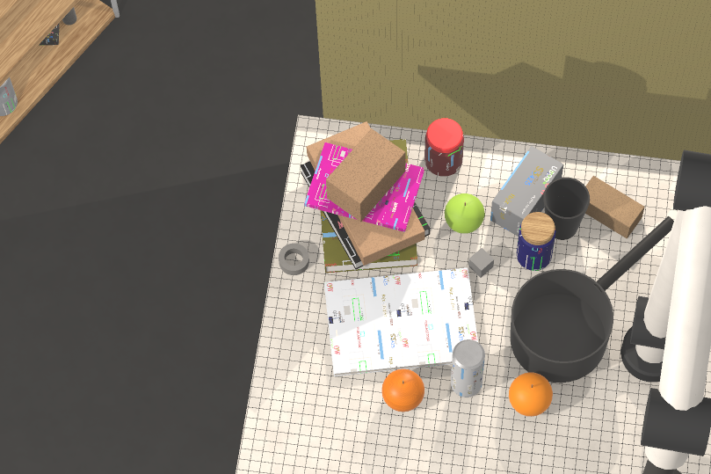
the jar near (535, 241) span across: 6 centimetres.
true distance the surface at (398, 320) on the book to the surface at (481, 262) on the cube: 17 centimetres.
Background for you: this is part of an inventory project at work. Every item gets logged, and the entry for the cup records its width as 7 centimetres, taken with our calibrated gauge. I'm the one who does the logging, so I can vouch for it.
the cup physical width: 7 centimetres.
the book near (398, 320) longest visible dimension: 23 centimetres.
